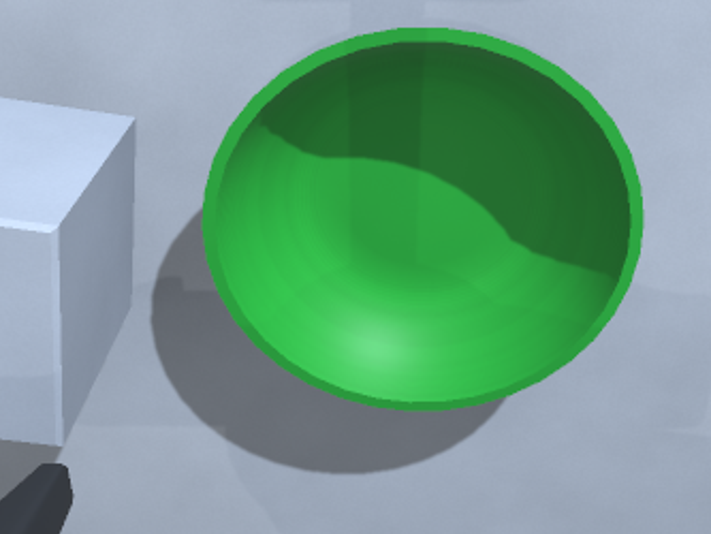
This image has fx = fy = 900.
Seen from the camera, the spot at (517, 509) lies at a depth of 289 millimetres.
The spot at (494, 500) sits 287 millimetres from the camera.
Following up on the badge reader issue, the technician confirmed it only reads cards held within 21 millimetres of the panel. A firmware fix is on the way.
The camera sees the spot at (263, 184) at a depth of 218 millimetres.
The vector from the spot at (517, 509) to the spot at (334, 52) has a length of 169 millimetres.
